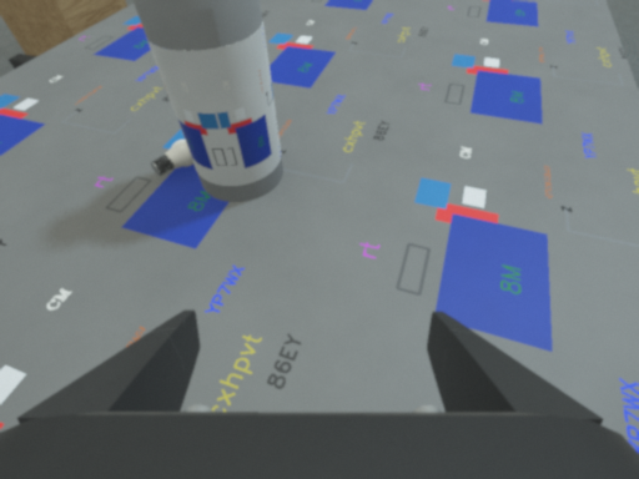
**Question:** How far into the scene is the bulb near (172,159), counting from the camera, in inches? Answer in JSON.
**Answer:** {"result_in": 10.2}

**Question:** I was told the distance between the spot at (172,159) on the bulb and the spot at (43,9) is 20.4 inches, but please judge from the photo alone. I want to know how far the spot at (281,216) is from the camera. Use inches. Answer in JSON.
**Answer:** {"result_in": 9.4}

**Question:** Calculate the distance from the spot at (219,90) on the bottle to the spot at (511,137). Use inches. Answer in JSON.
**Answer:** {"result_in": 8.9}

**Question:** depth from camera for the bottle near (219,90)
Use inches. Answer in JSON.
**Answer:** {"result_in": 7.4}

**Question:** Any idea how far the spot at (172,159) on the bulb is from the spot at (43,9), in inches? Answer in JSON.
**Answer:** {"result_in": 100.9}

